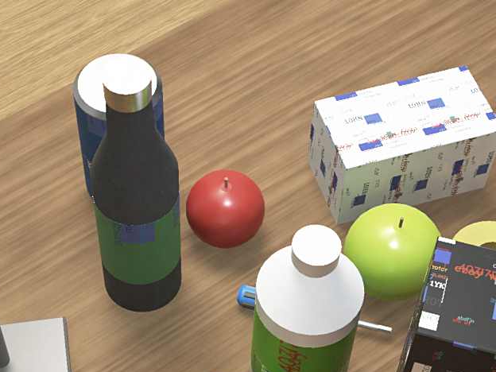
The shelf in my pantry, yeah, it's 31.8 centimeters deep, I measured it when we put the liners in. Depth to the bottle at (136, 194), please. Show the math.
True size ≈ 5.8 cm
Edges: (92, 186), (178, 183)
Apparent size = √((178 − 92)² + (186 − 183)²) = 86 px
Focal length ≈ 1120 px
Distance = focal length × true size / apparent size = 1120 × 5.8 / 86 = 75.5 cm
